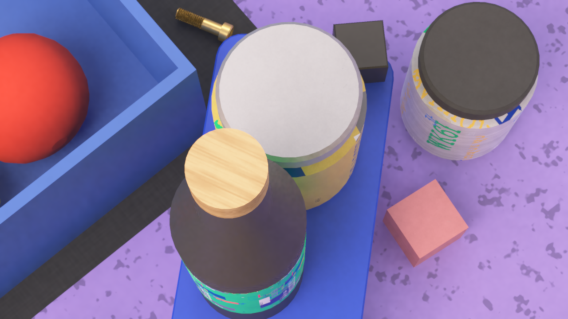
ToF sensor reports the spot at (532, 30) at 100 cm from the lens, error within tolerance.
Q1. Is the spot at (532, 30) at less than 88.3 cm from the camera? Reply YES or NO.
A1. NO

